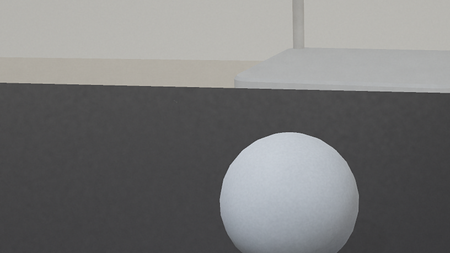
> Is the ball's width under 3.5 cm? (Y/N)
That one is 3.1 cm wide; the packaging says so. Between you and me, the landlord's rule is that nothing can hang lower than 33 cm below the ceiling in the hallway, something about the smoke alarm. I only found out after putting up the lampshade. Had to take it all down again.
Y
